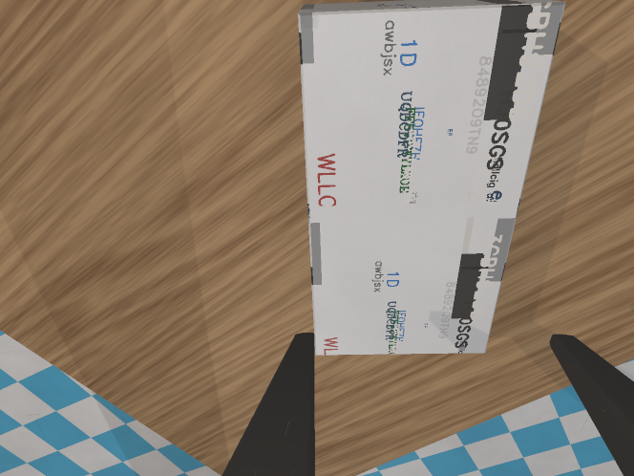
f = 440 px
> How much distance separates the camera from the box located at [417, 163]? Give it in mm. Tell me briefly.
Its depth is about 169 millimeters.
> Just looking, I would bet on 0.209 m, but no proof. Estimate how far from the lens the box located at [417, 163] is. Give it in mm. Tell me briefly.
About 169 millimeters.
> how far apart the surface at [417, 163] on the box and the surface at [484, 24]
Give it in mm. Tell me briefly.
About 51 millimeters.
